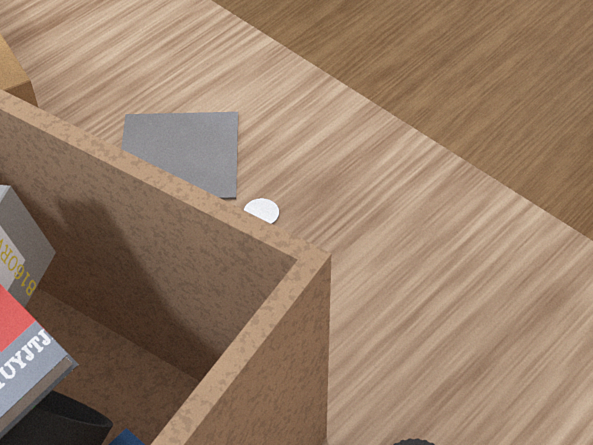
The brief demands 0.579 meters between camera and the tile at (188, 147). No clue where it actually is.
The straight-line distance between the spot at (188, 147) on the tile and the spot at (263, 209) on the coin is 0.078 meters.
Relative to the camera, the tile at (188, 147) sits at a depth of 0.699 meters.
